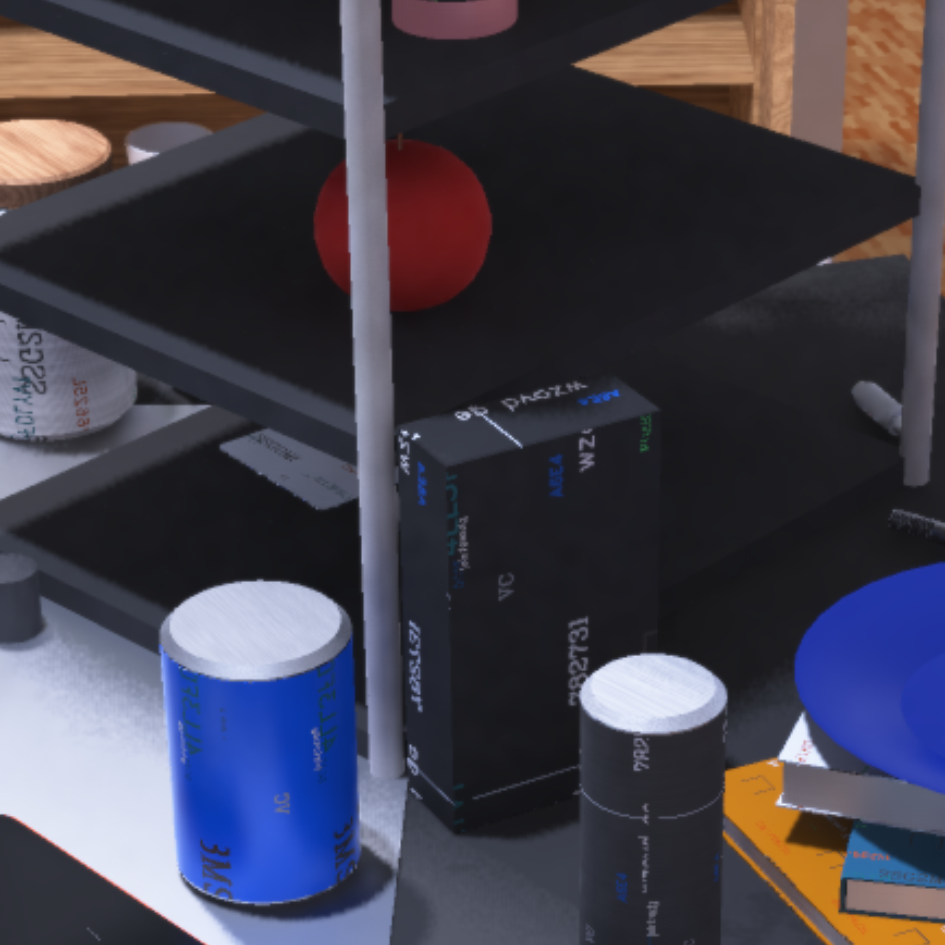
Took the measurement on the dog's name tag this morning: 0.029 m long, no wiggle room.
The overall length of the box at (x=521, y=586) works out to 0.17 m.
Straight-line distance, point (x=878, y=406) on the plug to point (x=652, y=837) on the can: 0.52 m.
